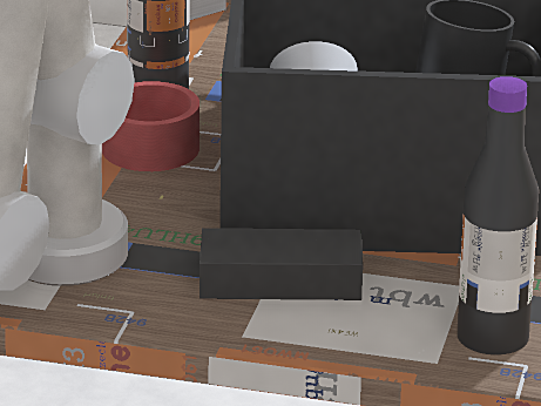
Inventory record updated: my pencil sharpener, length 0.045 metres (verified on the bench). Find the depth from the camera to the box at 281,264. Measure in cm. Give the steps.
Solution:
Actual size ~ 13.5 cm
Edges: (200, 263), (361, 264)
Size in pixels = sqrt((361 - 200)**2 + (264 - 263)**2) = 161 px
Focal length ~ 2520 px
Depth = focal length * actual size / size in pixels = 2520 * 13.5 / 161 = 211.3 cm
